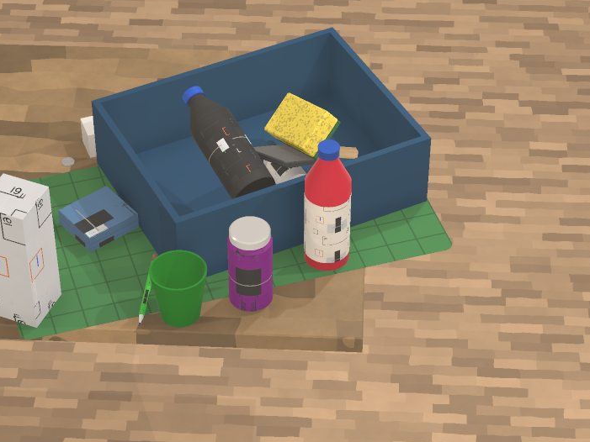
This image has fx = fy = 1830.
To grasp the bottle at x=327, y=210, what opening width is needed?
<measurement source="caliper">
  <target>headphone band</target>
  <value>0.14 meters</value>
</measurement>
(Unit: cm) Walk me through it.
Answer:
Depth ~ 251.8 cm
Opposite edges: (305, 204), (350, 205)
Span in pixels = sqrt((350 - 305)**2 + (205 - 204)**2) = 45 px
Real span = depth * span in pixels / focal length = 251.8 * 45 / 1830 = 6.2 cm
